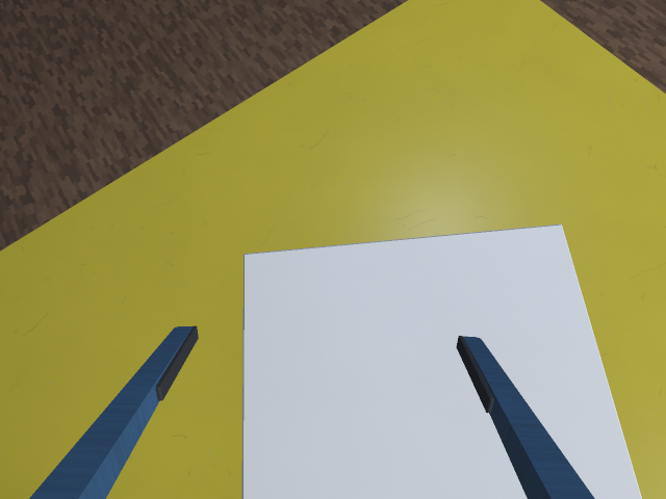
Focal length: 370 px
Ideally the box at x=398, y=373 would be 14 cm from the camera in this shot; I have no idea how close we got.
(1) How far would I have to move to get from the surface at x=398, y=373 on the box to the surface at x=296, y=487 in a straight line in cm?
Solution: 5.9 centimetres
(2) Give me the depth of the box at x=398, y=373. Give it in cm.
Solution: I'd estimate 15.4 centimetres.
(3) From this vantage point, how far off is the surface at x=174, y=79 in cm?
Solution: I'd say 110.9 centimetres.
